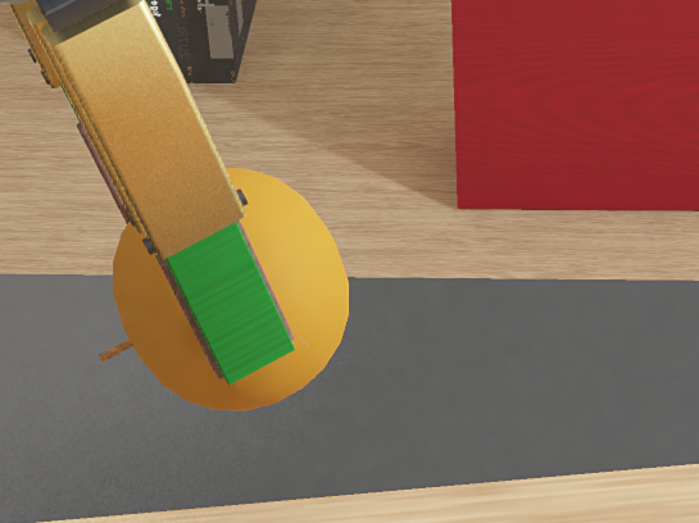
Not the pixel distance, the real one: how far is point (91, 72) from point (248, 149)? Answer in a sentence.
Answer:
The 3D distance between point (91, 72) and point (248, 149) comes to 2005 mm.
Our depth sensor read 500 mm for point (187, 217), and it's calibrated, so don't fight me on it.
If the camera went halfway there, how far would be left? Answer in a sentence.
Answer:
That comes to 250 mm.
